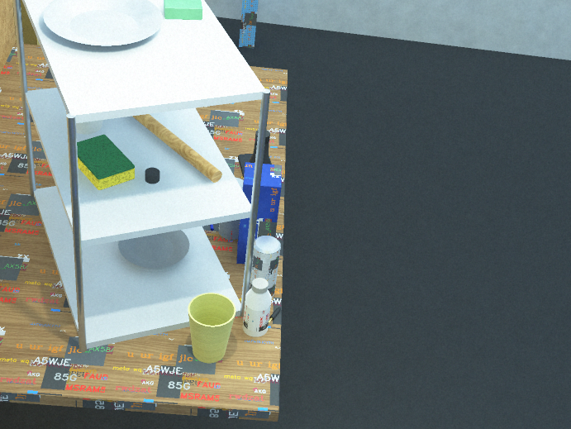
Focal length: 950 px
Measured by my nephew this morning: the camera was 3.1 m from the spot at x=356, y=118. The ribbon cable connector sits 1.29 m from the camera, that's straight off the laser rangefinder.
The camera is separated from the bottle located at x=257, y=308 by 1.38 m.
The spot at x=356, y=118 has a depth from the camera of 3.1 m.
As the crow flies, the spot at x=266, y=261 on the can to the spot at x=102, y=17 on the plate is 0.42 m.
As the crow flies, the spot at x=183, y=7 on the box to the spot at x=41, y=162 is 0.52 m.
